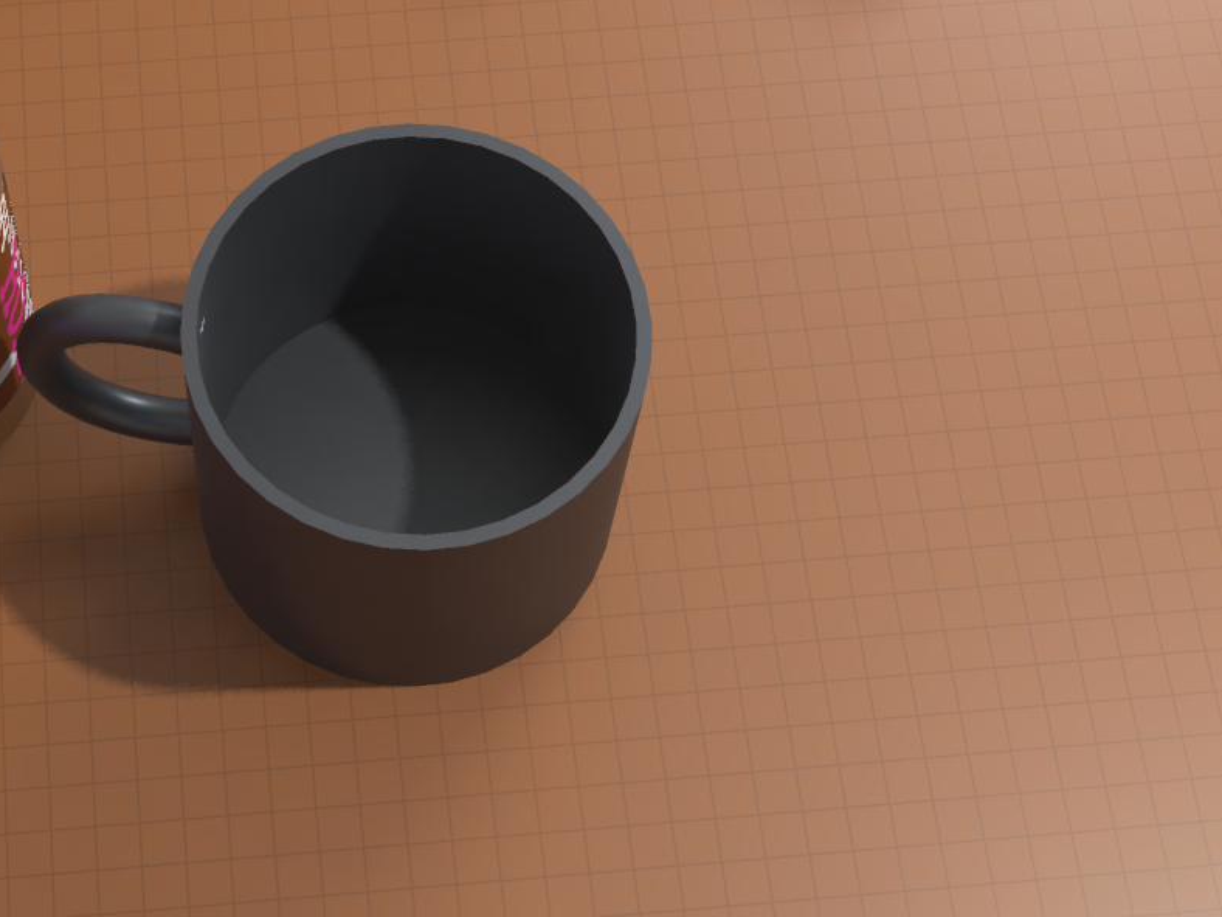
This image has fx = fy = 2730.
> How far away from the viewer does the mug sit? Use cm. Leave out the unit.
60.5
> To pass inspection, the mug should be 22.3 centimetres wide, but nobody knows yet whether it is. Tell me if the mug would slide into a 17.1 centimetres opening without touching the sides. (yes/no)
yes
